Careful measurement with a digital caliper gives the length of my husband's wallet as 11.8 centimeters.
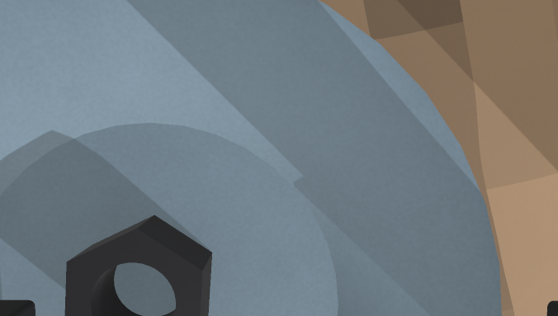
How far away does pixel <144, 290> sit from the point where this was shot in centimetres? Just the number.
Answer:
11.2
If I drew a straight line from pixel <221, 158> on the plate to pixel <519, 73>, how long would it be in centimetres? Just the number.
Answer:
6.9
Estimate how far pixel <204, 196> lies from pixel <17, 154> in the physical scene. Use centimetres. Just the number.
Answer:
3.9
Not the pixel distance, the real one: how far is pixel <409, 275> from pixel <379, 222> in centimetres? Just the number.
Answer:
1.3
